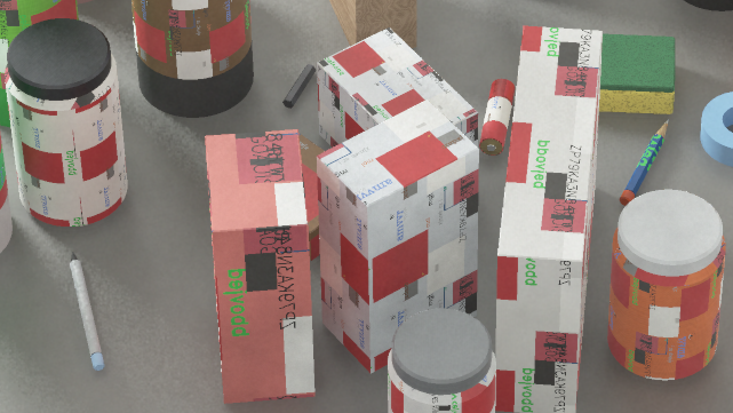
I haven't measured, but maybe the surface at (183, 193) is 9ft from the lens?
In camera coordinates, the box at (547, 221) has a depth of 7ft.
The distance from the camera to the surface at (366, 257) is 7ft.
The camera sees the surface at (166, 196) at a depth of 8ft.
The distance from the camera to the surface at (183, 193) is 8ft.
